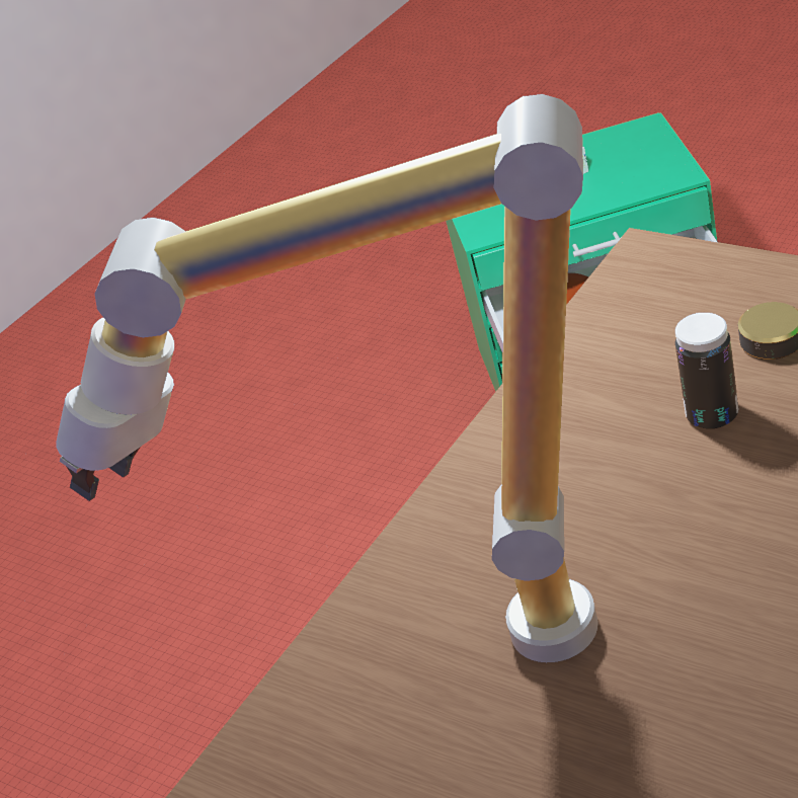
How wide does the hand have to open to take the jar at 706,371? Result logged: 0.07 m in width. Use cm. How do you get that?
Real span ≈ 7.0 cm (your figure)
So the width is 7.0 cm.
